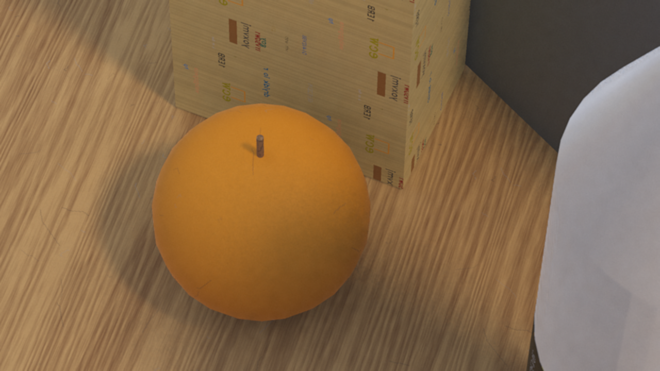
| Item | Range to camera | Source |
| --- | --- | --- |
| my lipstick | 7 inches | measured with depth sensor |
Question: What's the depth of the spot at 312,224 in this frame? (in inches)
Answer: ~35 inches

